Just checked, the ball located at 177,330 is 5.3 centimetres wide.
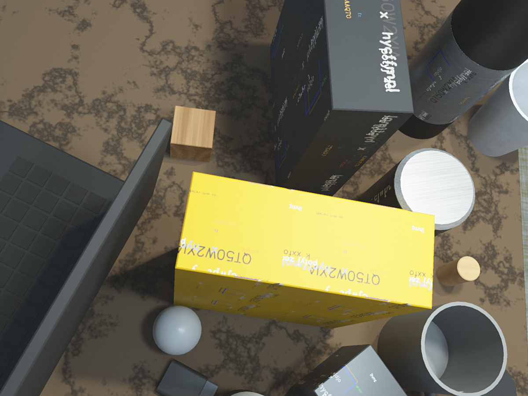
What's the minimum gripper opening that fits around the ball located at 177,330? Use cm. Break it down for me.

Actual size ≈ 5.3 cm, as given
Answer: 5.3 cm
